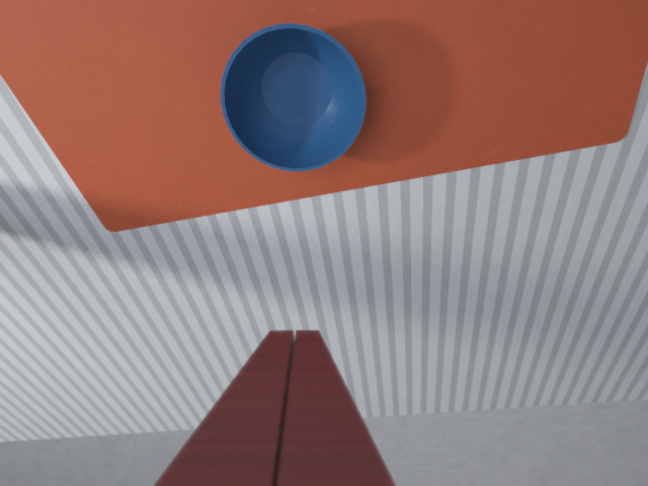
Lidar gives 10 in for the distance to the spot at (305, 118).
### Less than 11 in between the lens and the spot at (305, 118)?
yes

